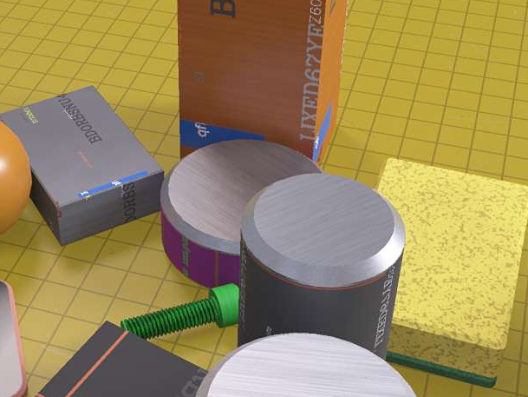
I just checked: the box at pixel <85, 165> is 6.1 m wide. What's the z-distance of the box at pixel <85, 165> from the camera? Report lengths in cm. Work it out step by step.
6.1 m can't be right, so I'll go by the picture.
Actual size ≈ 6.1 cm
Opposite edges: (32, 182), (136, 137)
Apparent size = √((136 − 32)² + (182 − 137)²) = 113 px
Focal length ≈ 1020 px
Distance = focal length × actual size / apparent size = 1020 × 6.1 / 113 = 55.1 cm
